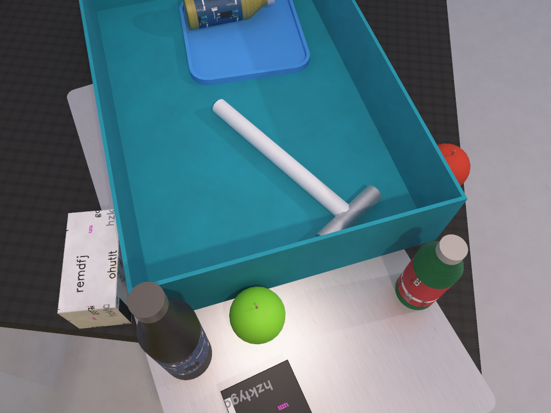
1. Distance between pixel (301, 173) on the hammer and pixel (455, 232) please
23.4 cm.
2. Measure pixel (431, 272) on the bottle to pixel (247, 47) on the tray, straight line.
51.4 cm.
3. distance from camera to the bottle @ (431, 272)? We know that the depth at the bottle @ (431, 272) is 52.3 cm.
52.3 cm.
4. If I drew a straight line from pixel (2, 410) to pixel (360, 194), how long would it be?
115.6 cm.
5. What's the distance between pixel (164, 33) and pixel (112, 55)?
10 cm.
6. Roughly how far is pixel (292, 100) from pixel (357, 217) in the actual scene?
24 cm.
